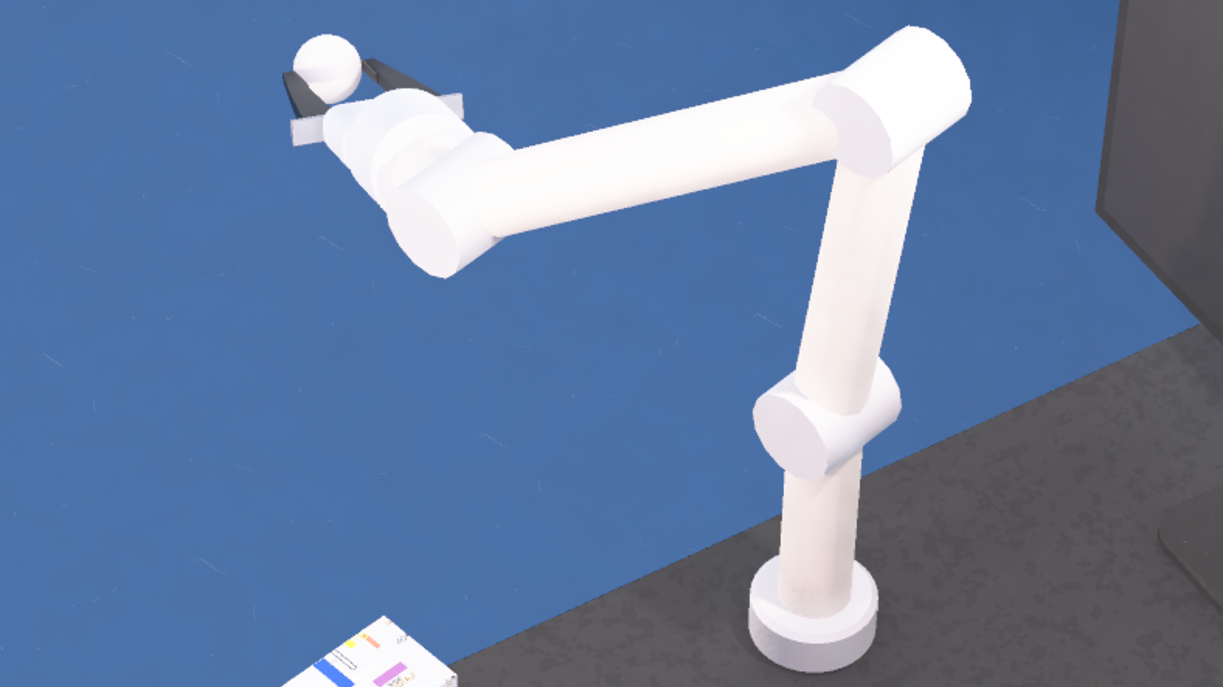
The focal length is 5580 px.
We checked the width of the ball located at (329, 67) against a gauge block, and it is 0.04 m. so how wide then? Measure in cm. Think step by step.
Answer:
Physical size = 4.0 cm (as stated)
Answer: 4.0 cm
